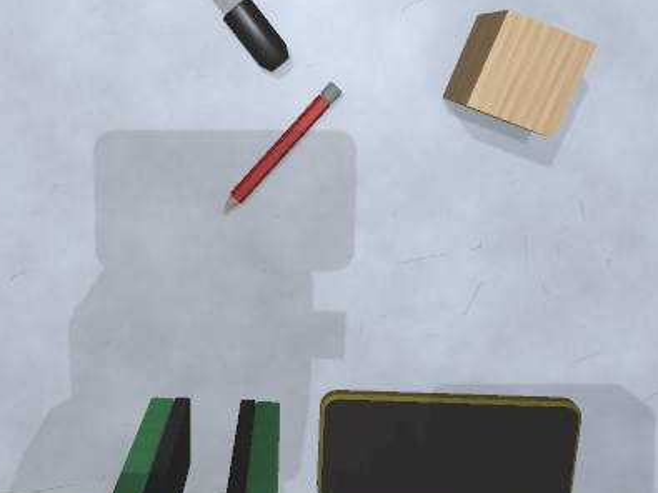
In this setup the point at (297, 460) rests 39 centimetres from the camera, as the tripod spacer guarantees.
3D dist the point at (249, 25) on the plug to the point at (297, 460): 23.9 centimetres
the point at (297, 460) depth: 39 centimetres
